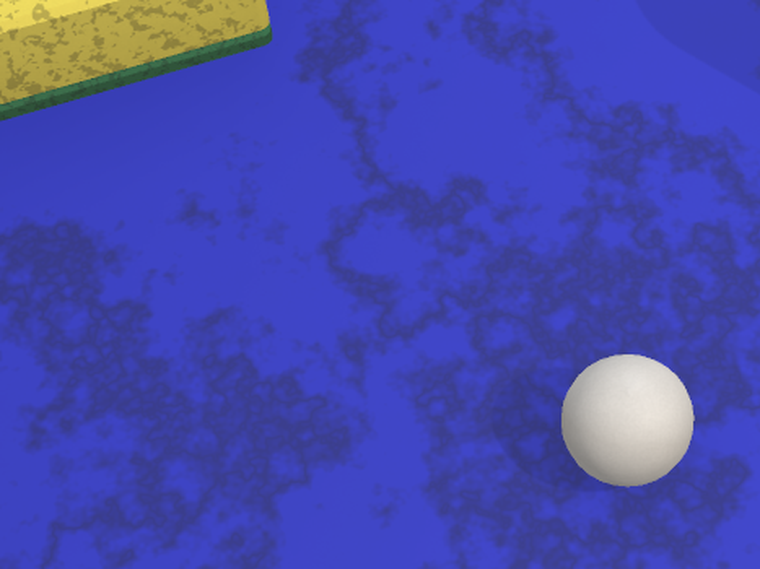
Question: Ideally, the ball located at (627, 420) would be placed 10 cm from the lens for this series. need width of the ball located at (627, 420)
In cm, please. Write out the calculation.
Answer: Distance from the camera ≈ 42.3 cm
Endpoints: (562, 420), (692, 420)
Apparent size = 692 − 562 = 130 px
Focal length ≈ 1790 px
Physical size = distance from the camera × apparent size ÷ focal length = 42.3 × 130 ÷ 1790 = 3.1 cm
